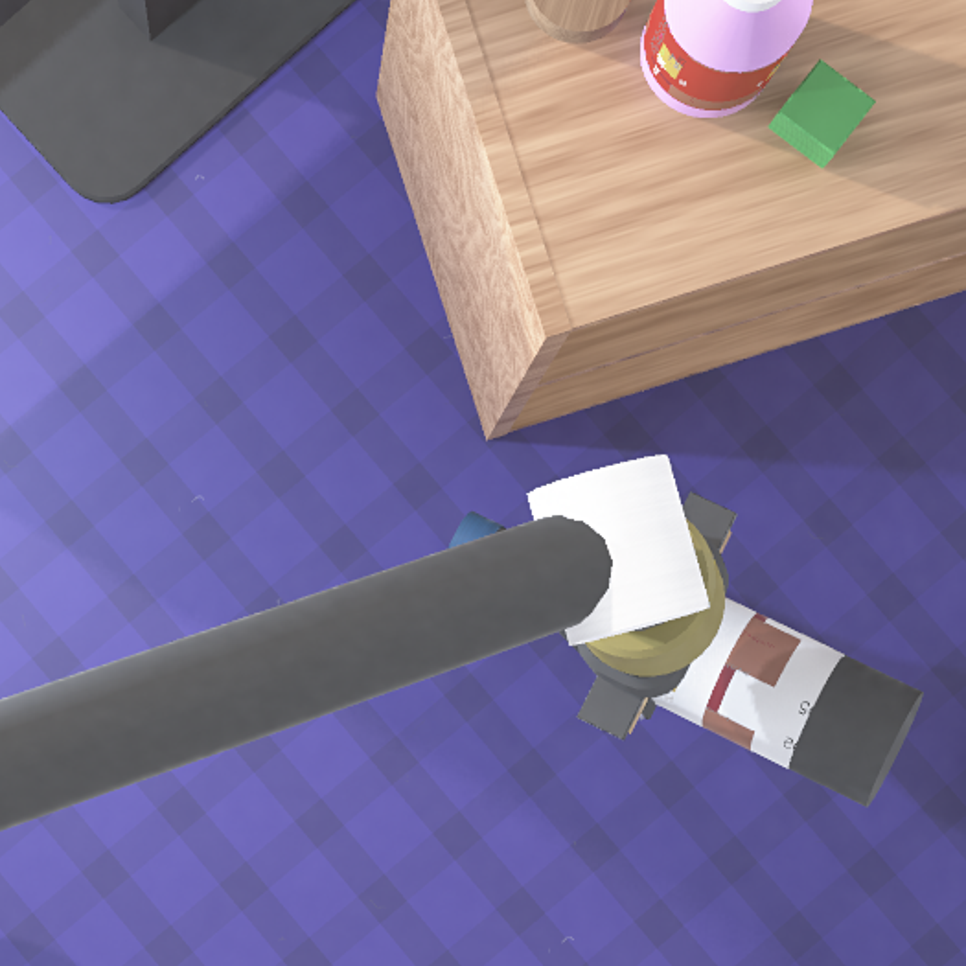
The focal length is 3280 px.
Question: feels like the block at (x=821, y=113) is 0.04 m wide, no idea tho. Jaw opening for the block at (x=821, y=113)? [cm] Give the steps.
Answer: Depth ≈ 134.1 cm
Edge pixels: (793, 92), (849, 135)
Size in pixels = √((849 − 793)² + (135 − 92)²) = 71 px
Real size = depth × size in pixels / focal length = 134.1 × 71 / 3280 = 2.9 cm
